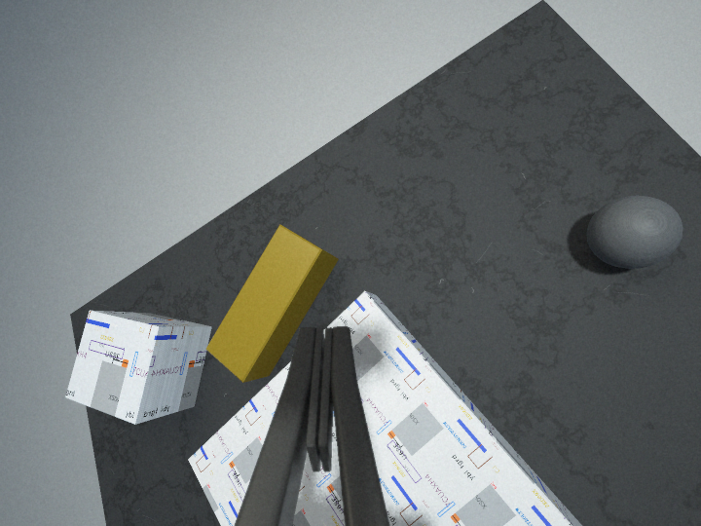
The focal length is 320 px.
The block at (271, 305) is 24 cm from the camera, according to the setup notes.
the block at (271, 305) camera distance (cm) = 24
